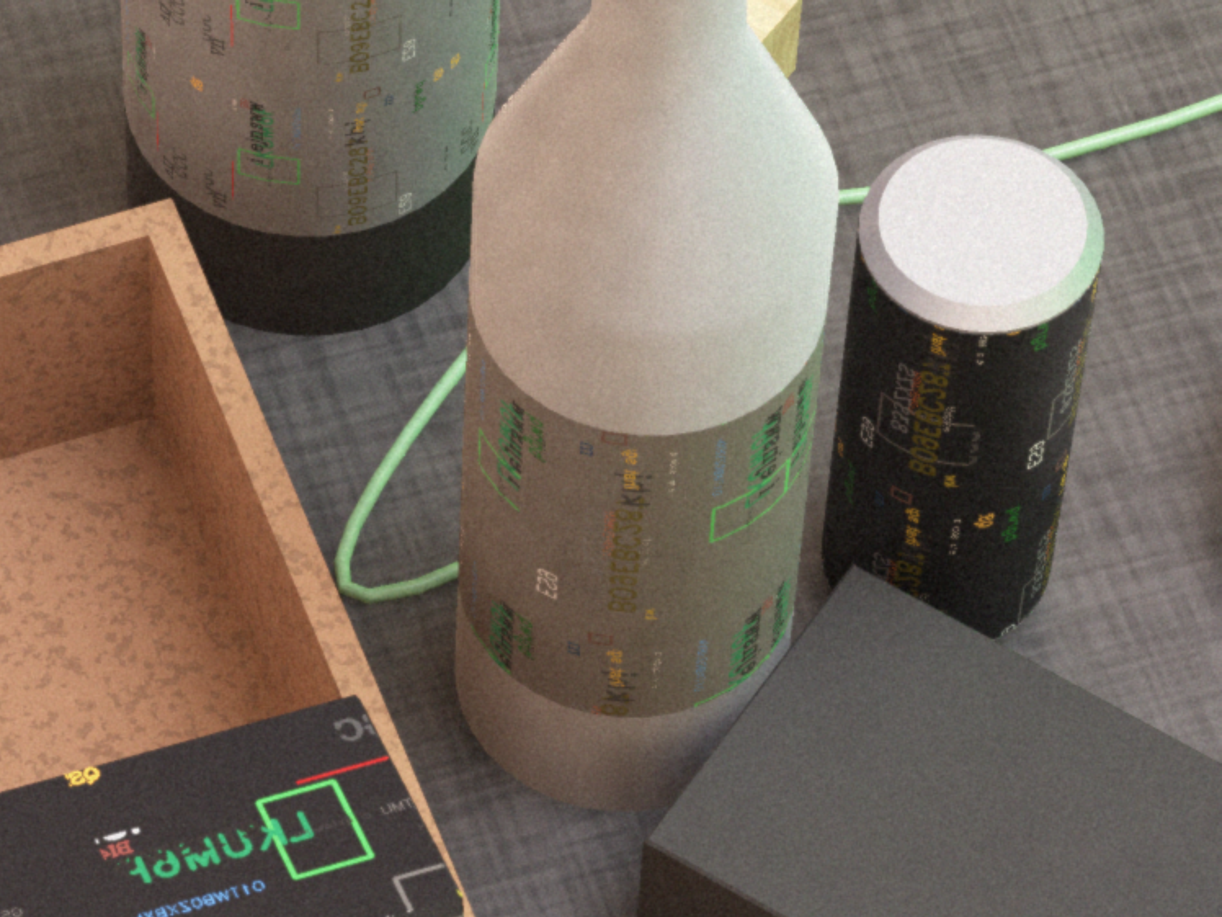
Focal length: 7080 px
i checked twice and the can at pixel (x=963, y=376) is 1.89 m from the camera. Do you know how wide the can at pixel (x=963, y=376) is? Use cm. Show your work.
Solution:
Depth = 189.0 cm (as stated)
Endpoints: (841, 362), (1077, 401)
Apparent size = √((1077 - 841)² + (401 - 362)²) = 239 px
True size = depth × apparent size / focal length = 189.0 × 239 / 7080 = 6.4 cm
